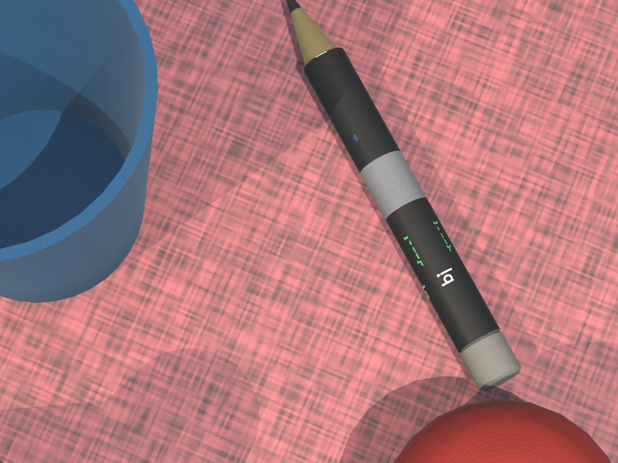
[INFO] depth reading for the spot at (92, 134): 517 millimetres
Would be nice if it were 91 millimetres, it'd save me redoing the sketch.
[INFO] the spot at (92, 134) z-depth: 517 millimetres
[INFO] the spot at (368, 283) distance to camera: 509 millimetres
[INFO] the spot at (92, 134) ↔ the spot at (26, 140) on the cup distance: 19 millimetres
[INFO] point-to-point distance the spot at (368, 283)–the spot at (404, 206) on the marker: 25 millimetres
